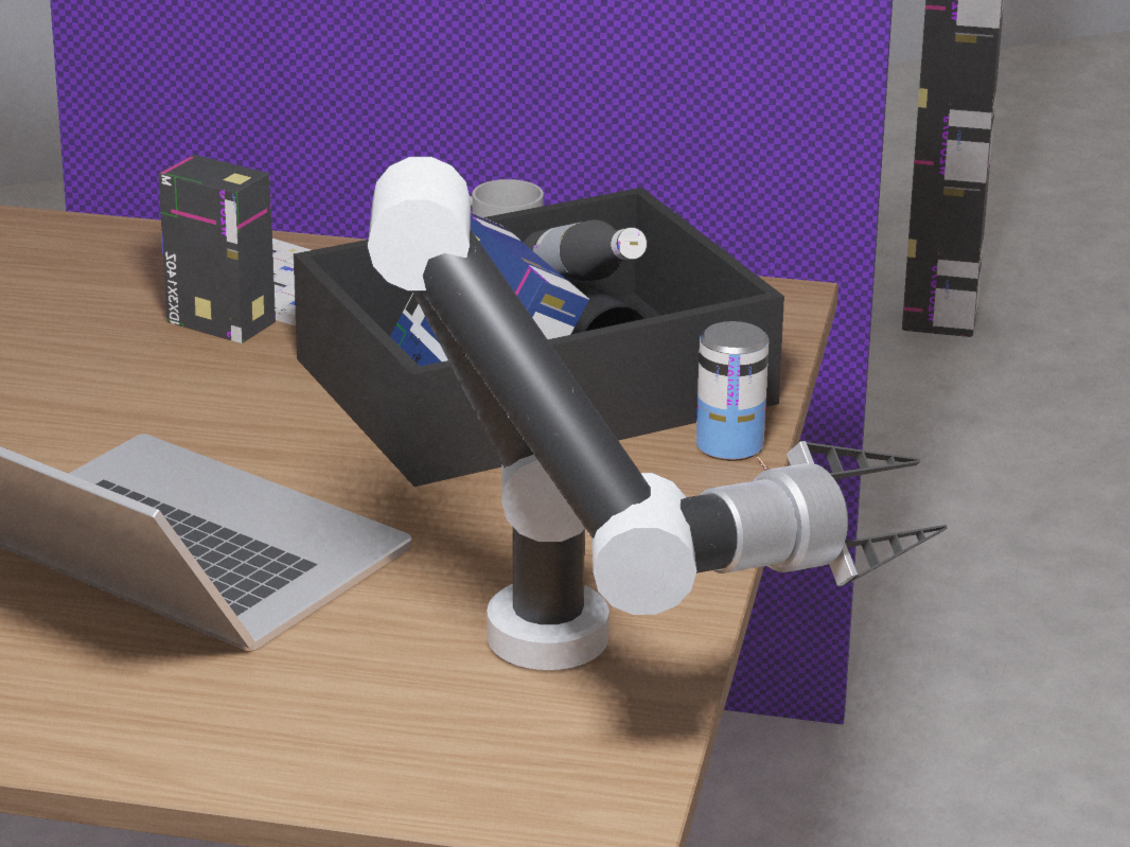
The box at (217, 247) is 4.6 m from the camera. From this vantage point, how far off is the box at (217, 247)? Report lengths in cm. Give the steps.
Distance from the camera ≈ 460.0 cm (from the question)
No estimate is needed, so the answer is 460.0 cm.
